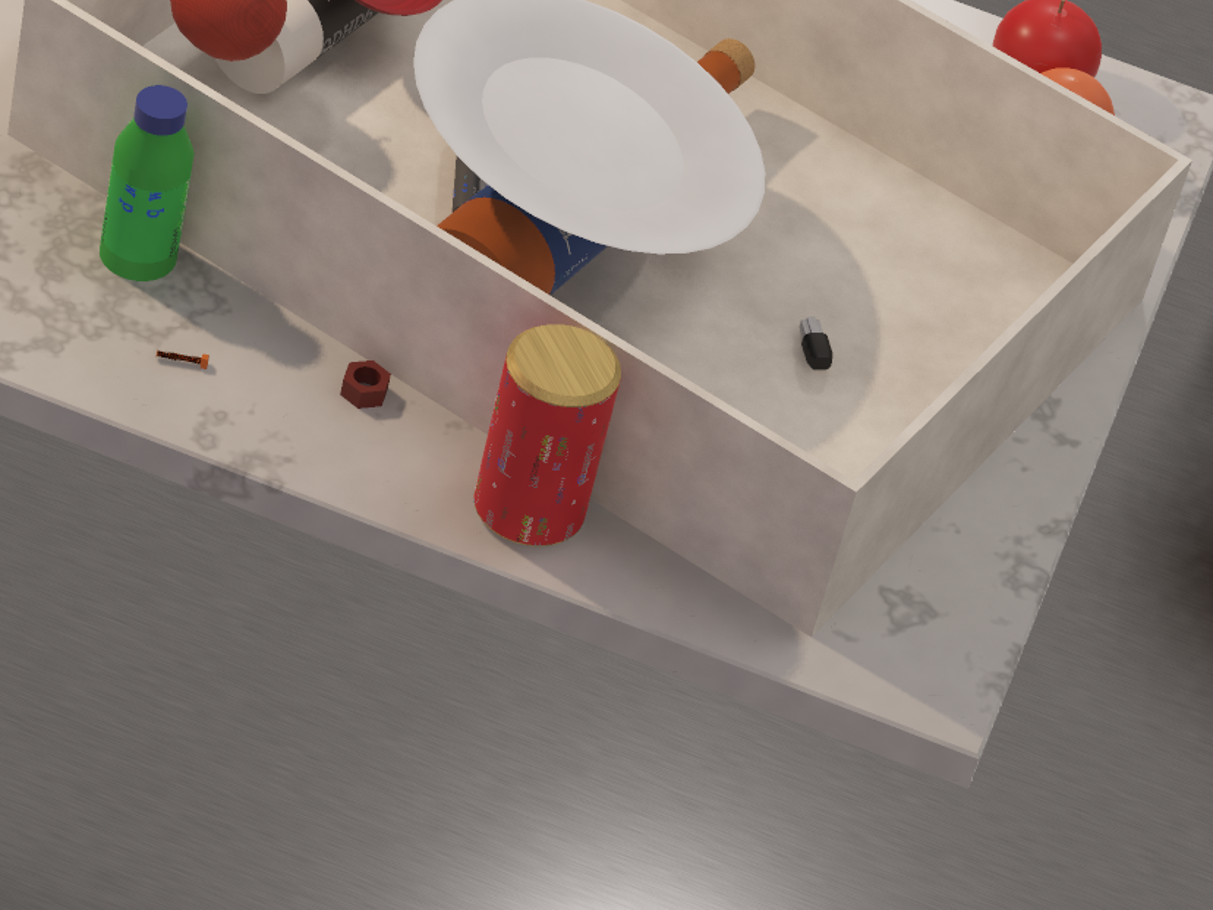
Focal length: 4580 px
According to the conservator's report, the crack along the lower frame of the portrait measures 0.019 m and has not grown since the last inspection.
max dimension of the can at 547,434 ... 0.13 m.
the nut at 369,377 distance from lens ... 2.72 m.
